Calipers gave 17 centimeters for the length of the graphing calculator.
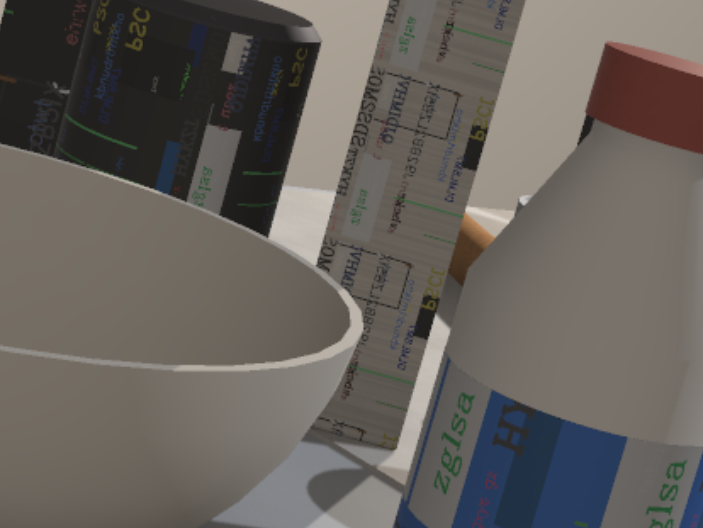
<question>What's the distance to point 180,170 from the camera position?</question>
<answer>63.3 centimeters</answer>
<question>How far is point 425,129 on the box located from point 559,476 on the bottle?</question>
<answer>25.7 centimeters</answer>
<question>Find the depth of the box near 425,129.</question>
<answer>59.5 centimeters</answer>
